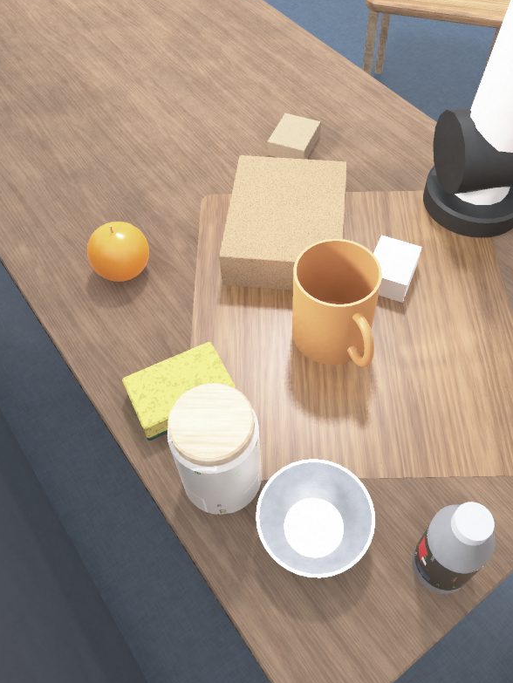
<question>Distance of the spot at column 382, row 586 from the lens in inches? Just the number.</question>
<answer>22.7</answer>
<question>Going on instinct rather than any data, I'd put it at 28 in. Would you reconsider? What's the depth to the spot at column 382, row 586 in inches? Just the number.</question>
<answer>22.7</answer>
